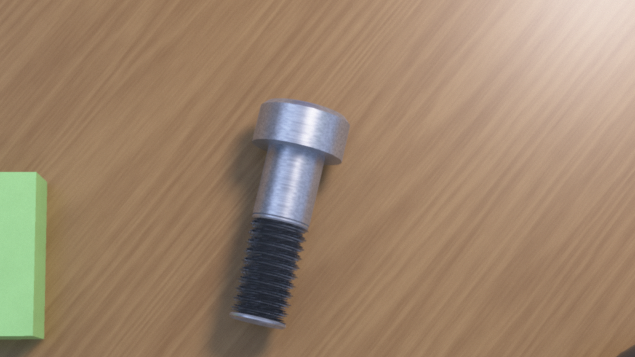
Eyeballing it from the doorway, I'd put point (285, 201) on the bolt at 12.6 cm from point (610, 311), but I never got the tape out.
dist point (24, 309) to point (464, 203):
15.3 cm
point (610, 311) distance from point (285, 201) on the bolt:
11.9 cm
